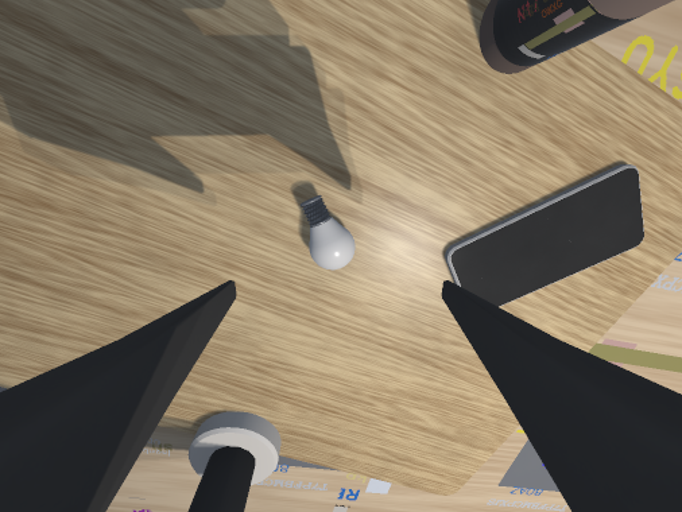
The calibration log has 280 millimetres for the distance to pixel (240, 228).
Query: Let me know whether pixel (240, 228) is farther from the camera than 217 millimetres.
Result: Yes.
